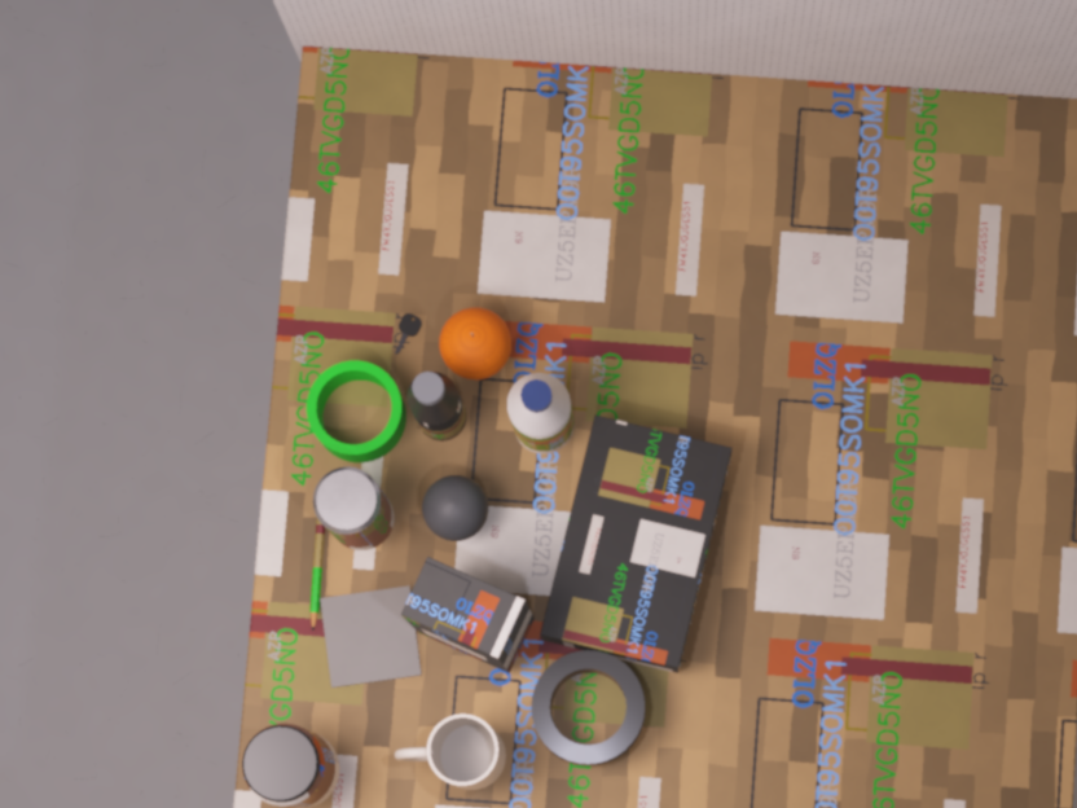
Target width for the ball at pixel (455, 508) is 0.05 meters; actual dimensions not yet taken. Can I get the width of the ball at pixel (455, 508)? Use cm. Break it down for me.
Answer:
Depth ≈ 236.3 cm
Endpoints: (422, 508), (487, 508)
Apparent size = 487 − 422 = 65 px
Focal length ≈ 2370 px
Physical size = depth × apparent size ÷ focal length = 236.3 × 65 ÷ 2370 = 6.5 cm
